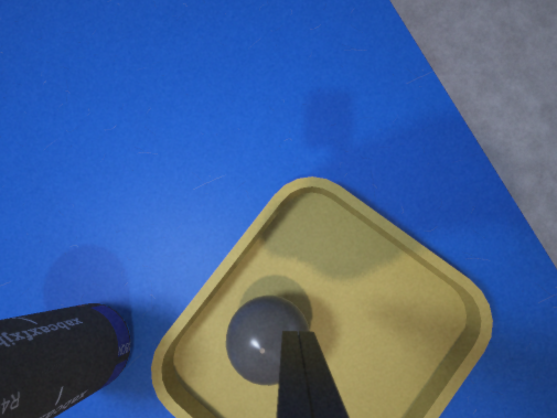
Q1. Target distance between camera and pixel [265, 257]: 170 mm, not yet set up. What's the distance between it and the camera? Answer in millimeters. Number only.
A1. 230

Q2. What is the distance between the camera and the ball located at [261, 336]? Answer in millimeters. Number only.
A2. 166

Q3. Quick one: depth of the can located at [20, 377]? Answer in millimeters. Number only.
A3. 141

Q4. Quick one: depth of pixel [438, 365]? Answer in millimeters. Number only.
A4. 202

